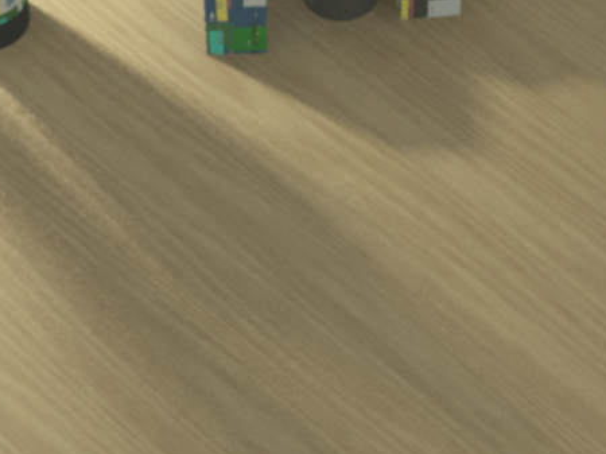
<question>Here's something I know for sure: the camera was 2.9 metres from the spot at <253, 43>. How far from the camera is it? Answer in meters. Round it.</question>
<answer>2.9</answer>
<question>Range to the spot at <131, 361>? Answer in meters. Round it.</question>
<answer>2.7</answer>
